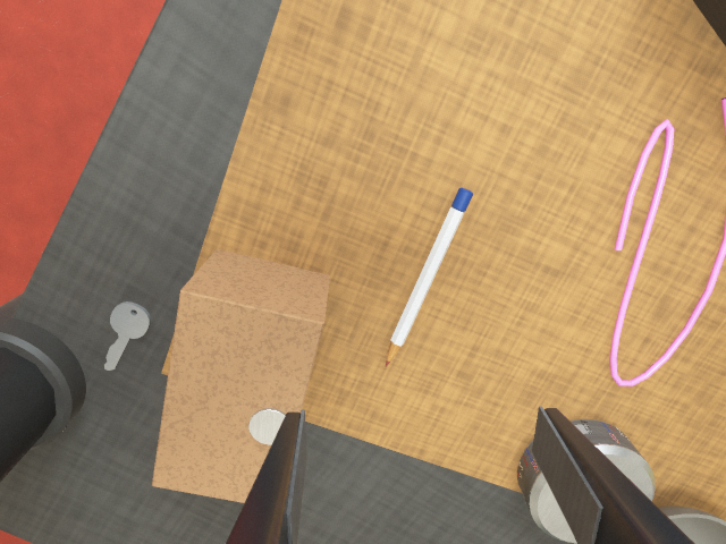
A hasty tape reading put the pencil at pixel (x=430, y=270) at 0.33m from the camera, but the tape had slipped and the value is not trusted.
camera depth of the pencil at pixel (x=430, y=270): 0.296m
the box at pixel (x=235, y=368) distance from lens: 0.248m
